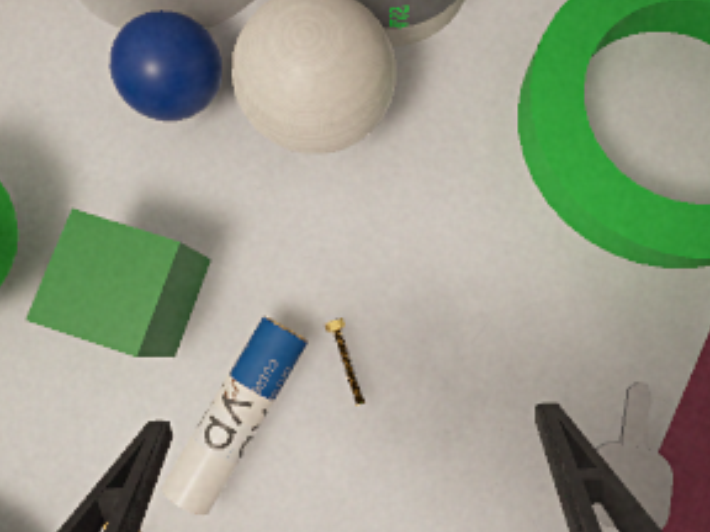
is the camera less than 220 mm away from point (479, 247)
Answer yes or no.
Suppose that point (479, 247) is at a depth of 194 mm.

Yes

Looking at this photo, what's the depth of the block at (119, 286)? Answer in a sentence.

The block at (119, 286) sits 167 mm from the camera.

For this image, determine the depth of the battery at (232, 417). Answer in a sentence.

The depth of the battery at (232, 417) is 176 mm.

